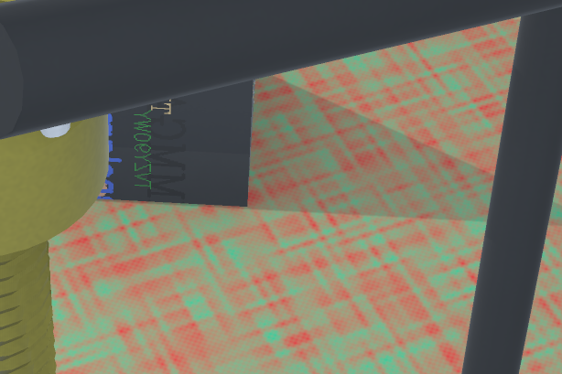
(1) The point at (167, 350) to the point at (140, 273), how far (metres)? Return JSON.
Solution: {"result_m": 0.027}
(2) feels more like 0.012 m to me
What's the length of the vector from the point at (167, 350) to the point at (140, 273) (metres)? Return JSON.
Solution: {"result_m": 0.027}
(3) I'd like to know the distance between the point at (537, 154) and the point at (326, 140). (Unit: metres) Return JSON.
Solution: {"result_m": 0.273}
